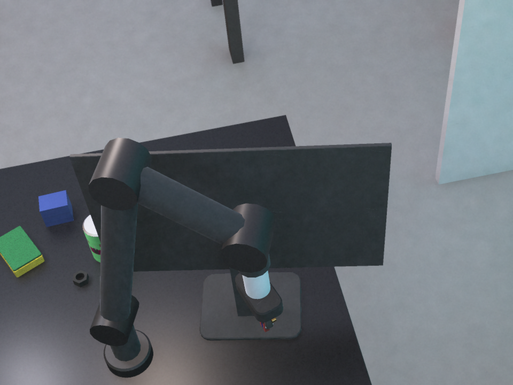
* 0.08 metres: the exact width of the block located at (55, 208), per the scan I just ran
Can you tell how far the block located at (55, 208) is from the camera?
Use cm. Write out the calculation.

Real size ~ 8.0 cm (as stated)
Edge pixels: (40, 212), (71, 205)
Size in pixels = sqrt((71 - 40)**2 + (212 - 205)**2) = 32 px
Focal length ~ 800 px
Depth = focal length * real size / size in pixels = 800 * 8.0 / 32 = 200.0 cm
